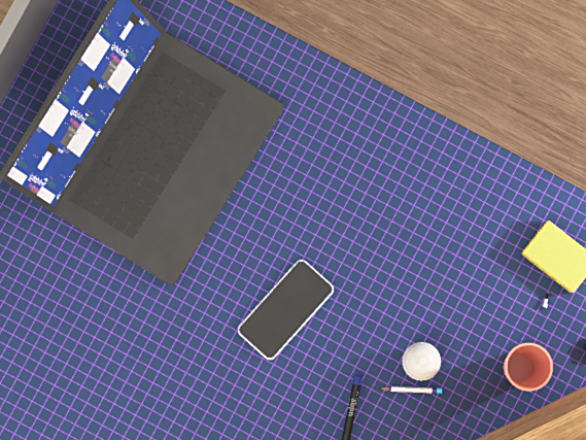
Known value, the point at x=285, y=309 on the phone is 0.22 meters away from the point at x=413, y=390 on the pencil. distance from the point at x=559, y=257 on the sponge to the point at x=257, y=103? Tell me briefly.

0.5 meters

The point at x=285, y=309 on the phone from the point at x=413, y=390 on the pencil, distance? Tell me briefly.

According to the information above, 0.22 meters.

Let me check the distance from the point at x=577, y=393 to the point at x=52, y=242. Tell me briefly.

0.79 meters

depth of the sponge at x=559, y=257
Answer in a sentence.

The camera is 2.69 meters from the sponge at x=559, y=257.

